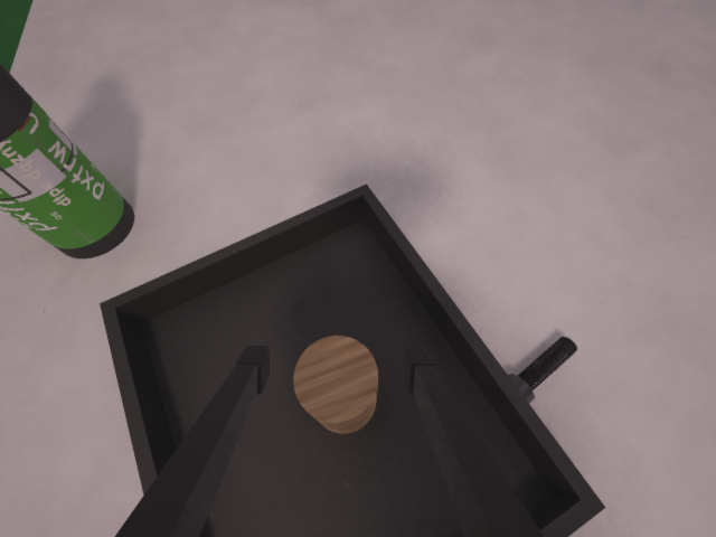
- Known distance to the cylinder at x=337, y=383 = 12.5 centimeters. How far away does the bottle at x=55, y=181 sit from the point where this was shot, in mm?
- 168 millimetres
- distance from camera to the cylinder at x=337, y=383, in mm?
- 125 millimetres
